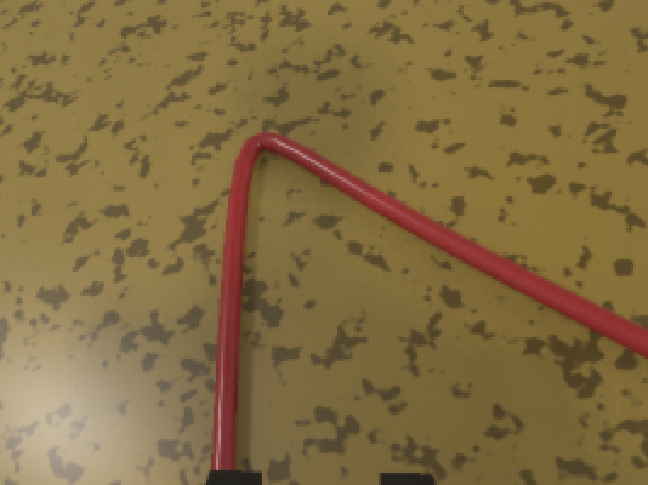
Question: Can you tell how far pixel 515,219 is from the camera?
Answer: 21.1 centimeters.

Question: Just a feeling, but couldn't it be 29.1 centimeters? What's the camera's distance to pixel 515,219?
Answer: 21.1 centimeters.

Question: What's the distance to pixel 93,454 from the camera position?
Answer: 19.6 centimeters.

